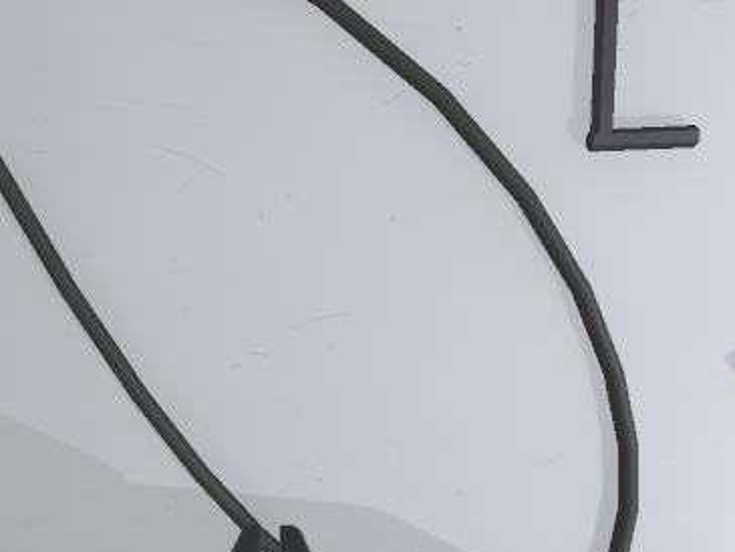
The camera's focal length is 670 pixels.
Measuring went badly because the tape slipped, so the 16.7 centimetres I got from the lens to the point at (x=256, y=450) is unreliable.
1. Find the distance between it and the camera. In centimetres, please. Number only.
22.2
